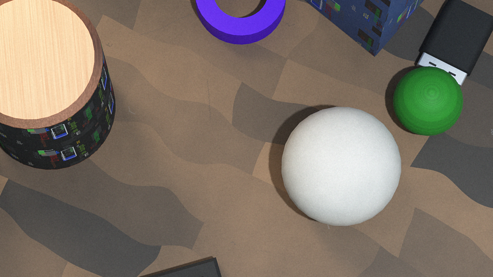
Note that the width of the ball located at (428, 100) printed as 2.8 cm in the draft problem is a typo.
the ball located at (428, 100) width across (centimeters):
3.9
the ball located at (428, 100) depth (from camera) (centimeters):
98
